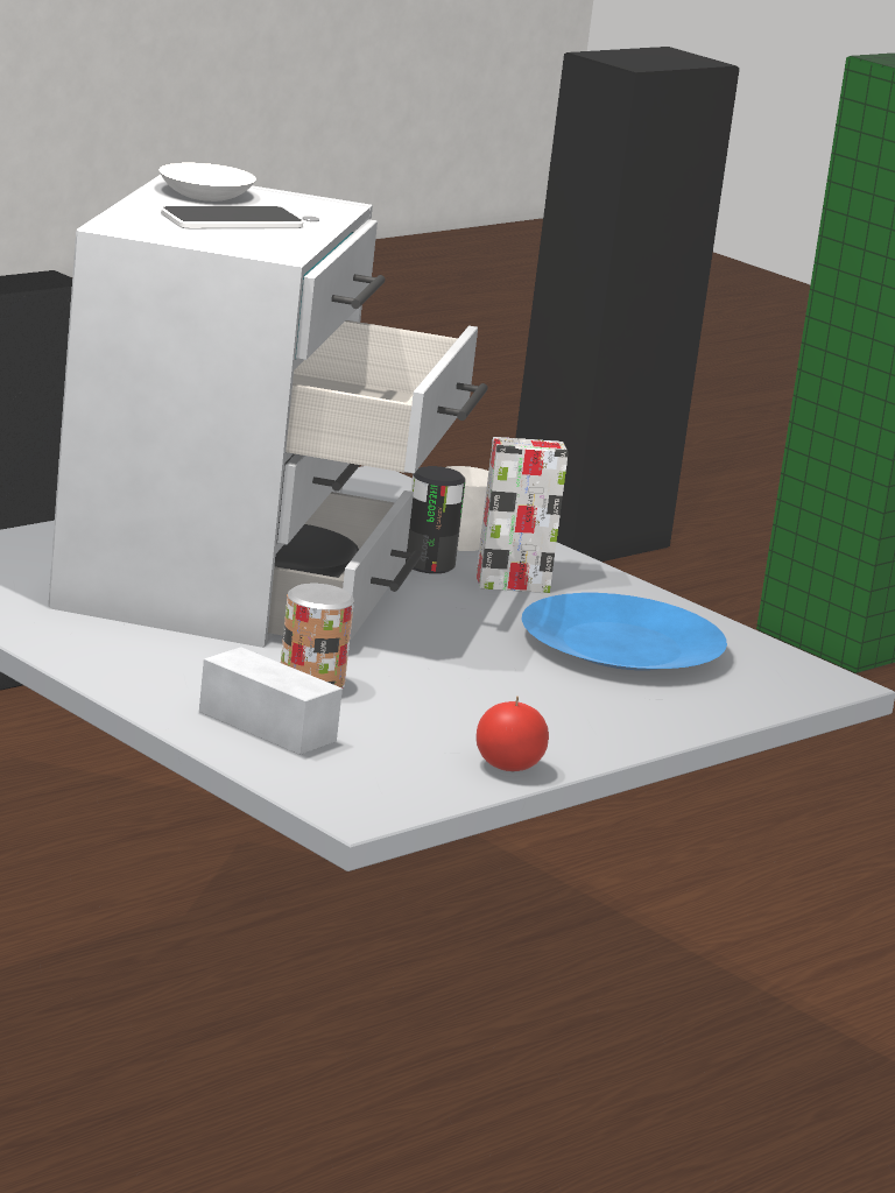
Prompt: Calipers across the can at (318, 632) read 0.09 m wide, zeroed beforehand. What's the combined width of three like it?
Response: 0.27 m

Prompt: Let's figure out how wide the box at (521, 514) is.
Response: about 0.12 m

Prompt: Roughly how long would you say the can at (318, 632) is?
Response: about 0.13 m

